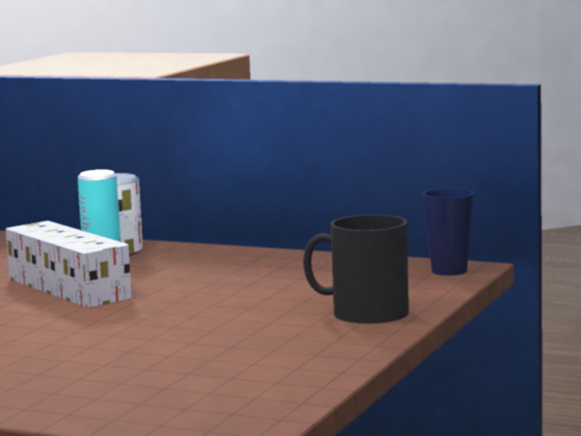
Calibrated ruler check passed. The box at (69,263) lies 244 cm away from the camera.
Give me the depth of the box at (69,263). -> 244 cm.
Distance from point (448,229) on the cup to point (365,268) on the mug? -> 30 cm.
